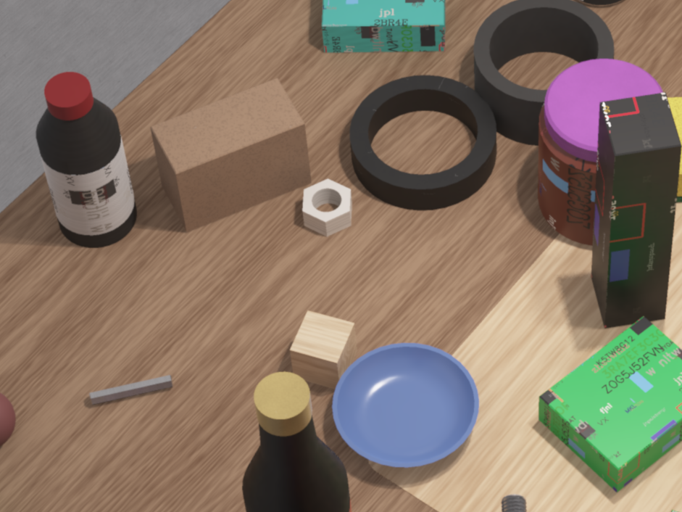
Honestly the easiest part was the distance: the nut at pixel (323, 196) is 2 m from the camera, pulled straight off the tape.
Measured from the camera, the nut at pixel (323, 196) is 2 m away.
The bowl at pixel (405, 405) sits 1.88 m from the camera.
